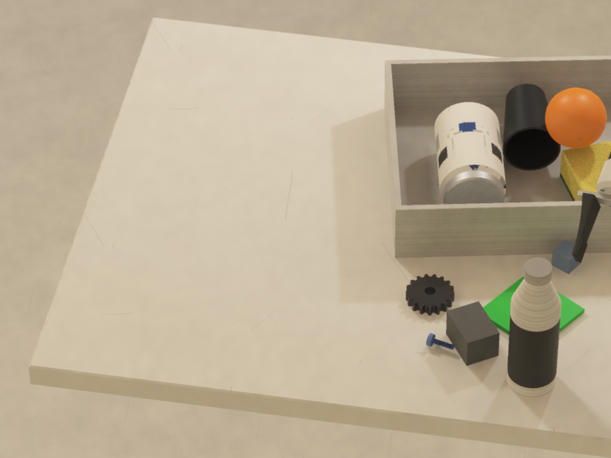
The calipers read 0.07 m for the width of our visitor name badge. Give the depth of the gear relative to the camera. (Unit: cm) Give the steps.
Real size ≈ 5.4 cm
Edge pixels: (406, 294), (454, 294)
Size in the image = 454 − 406 = 48 px
Focal length ≈ 2980 px
Depth = focal length × real size ÷ size in the image = 2980 × 5.4 ÷ 48 = 335.3 cm
